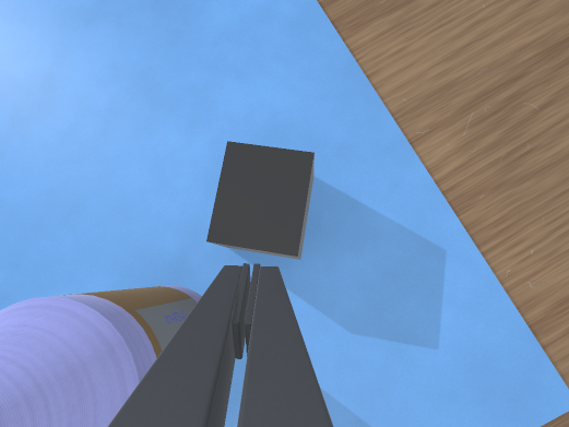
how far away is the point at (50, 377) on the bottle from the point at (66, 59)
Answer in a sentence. It comes to 8.7 in.
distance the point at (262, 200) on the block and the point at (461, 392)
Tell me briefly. Roughly 5.5 in.
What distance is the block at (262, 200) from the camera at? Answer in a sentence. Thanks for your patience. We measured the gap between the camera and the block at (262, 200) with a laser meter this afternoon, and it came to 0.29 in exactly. I think there's been a mix-up: it looks like 6.1 in, not 0.29 in.
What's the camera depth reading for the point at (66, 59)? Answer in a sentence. It's 8.8 in away.
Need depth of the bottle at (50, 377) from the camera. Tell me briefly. 3.3 in, roughly.
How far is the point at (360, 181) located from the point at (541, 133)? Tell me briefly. Approximately 4.3 in.
